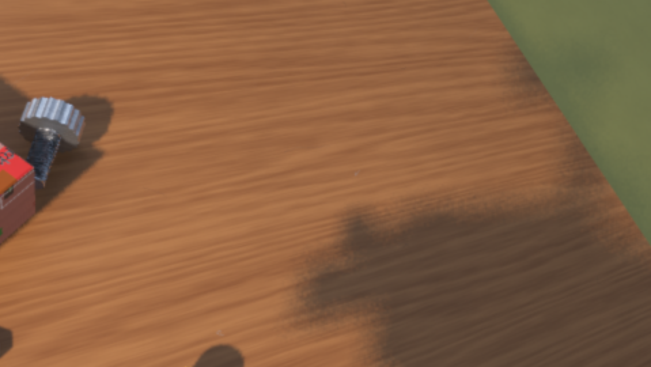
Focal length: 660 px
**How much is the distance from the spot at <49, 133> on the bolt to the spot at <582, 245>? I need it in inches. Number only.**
12.8

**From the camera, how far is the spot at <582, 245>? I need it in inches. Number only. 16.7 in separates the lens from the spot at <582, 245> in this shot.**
16.7

